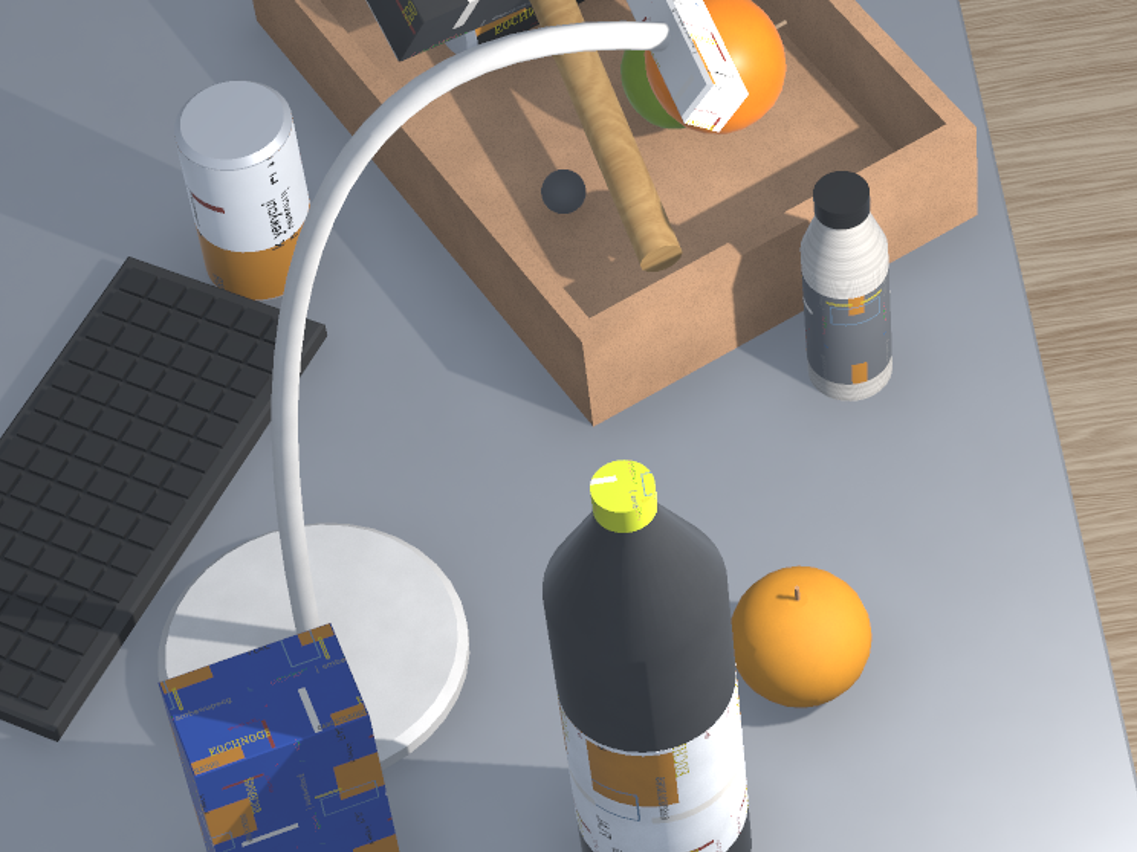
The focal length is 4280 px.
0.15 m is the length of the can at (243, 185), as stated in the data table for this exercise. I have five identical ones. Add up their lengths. 0.75 m
